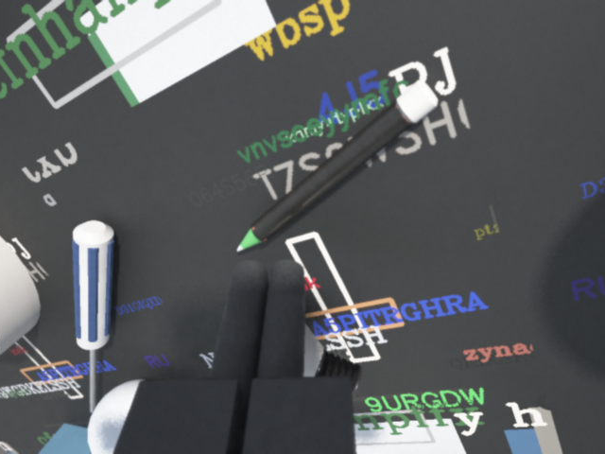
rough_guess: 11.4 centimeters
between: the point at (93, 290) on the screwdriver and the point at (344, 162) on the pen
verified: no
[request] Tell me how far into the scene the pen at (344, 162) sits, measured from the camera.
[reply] Somewhere near 11.3 centimeters.
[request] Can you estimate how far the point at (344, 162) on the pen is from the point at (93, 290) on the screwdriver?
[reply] 12.6 centimeters
